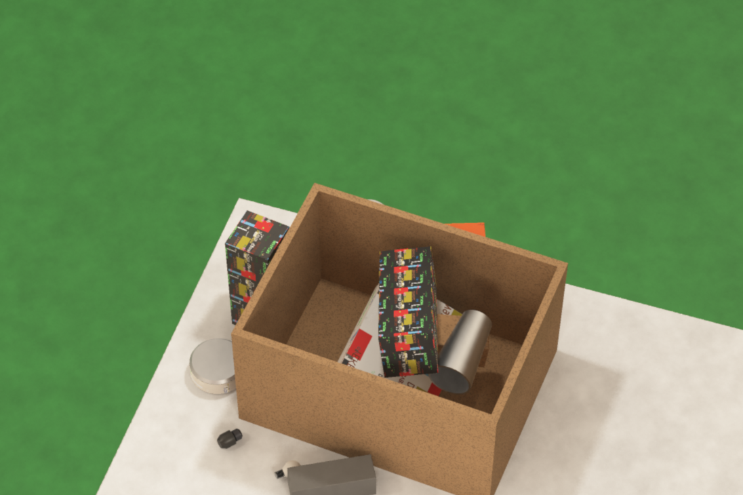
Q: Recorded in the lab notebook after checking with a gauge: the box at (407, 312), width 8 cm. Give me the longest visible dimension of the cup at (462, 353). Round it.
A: approx. 12 cm
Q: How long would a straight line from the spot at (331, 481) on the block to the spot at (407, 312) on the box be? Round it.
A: approx. 27 cm
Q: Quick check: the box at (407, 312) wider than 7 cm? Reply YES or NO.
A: YES
